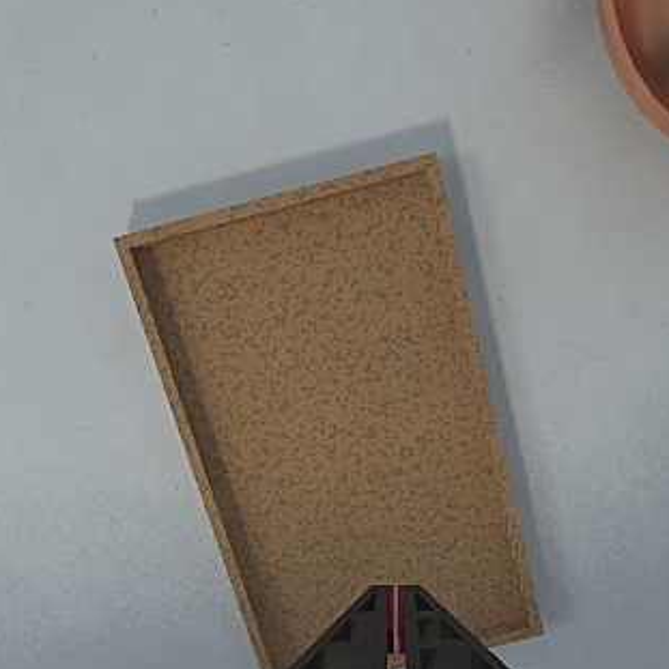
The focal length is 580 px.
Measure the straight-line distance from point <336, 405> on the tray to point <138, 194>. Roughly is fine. approx. 0.11 meters
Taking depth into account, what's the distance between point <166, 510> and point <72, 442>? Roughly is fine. approx. 0.05 meters
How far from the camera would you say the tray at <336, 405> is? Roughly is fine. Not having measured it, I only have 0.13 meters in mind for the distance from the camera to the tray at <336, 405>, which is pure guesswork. approx. 0.23 meters
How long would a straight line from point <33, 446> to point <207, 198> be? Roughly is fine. approx. 0.12 meters
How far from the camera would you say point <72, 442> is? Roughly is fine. approx. 0.24 meters
